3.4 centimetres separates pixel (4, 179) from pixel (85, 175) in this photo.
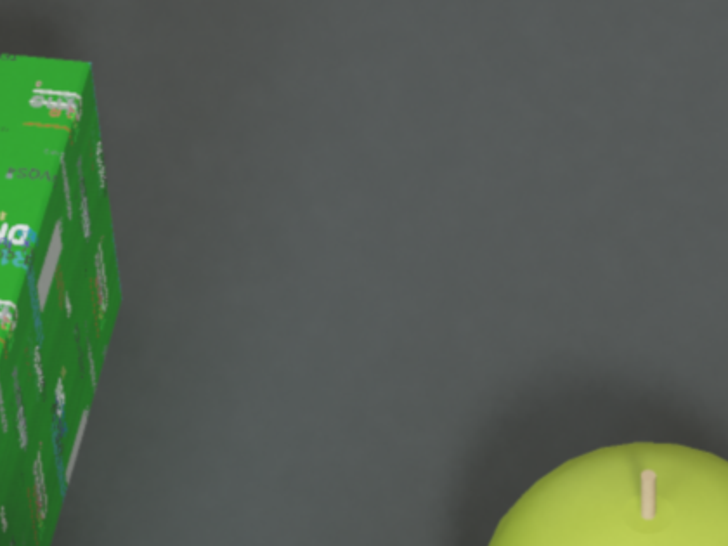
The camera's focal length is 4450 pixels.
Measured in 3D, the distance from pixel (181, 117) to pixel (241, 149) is 1.9 centimetres.
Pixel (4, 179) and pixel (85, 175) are 3.4 centimetres apart.
